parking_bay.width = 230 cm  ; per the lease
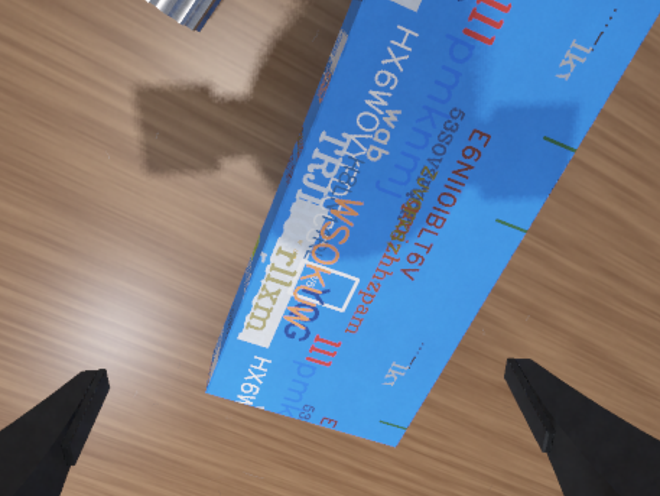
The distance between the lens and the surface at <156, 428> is 29.3 cm.
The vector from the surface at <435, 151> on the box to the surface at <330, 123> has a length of 3.9 cm.
